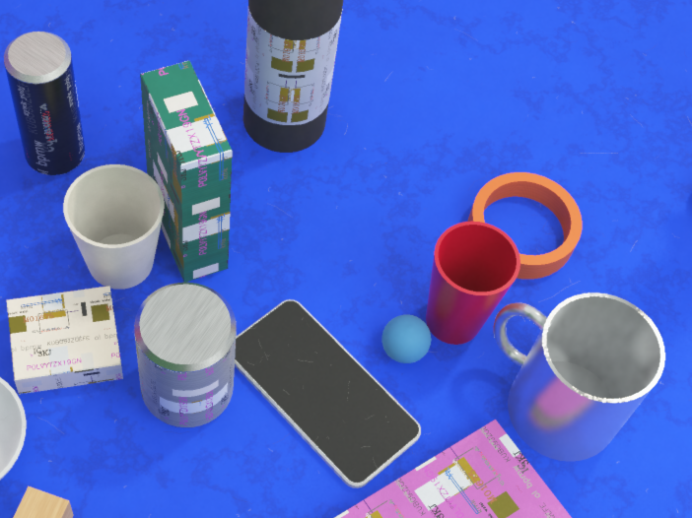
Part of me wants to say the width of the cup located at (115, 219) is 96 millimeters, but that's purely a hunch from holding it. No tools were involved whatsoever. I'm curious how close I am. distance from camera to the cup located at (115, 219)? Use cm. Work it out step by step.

Physical size ≈ 7.9 cm
Endpoints: (65, 216), (158, 234)
Size in the image = sqrt((158 - 65)^2 + (234 - 216)^2) = 95 px
Focal length ≈ 1200 px
Distance from the camera = focal length * physical size / size in the image = 1200 * 7.9 / 95 = 99.8 cm
